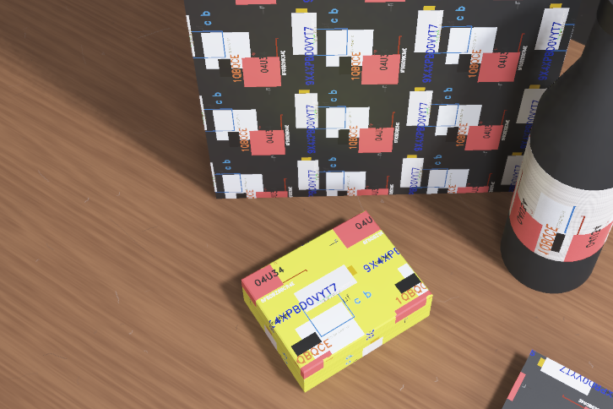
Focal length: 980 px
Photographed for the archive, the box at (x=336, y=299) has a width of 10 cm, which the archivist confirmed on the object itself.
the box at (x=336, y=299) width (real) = 10 cm
